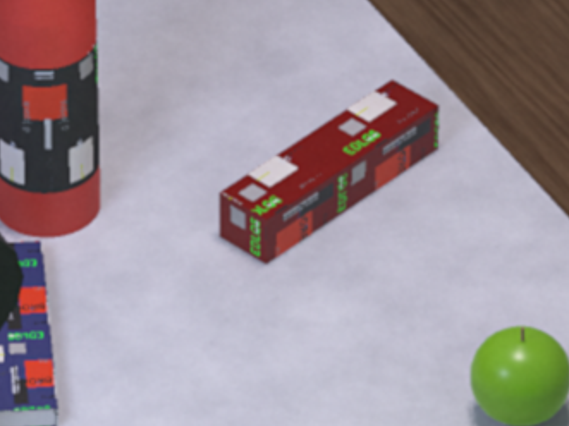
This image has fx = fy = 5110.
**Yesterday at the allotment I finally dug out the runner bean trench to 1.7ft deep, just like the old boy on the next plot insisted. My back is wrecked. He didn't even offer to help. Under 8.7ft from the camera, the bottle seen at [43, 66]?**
no

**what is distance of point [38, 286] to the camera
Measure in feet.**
11.6ft

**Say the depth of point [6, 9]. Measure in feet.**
11.5ft

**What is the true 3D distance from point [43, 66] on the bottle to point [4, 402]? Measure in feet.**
0.8ft

